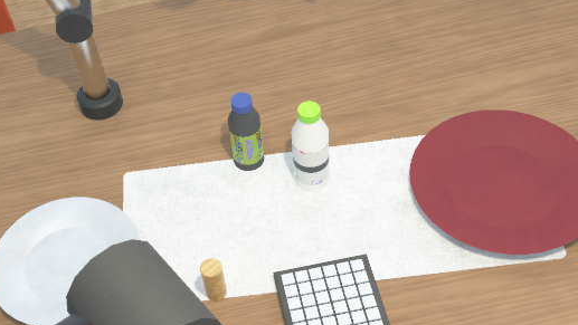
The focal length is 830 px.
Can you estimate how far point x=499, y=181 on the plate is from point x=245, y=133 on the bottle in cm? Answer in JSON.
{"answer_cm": 37.1}
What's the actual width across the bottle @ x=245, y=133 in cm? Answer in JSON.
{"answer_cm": 4.5}
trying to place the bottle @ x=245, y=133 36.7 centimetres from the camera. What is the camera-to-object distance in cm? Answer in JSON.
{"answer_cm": 119.6}
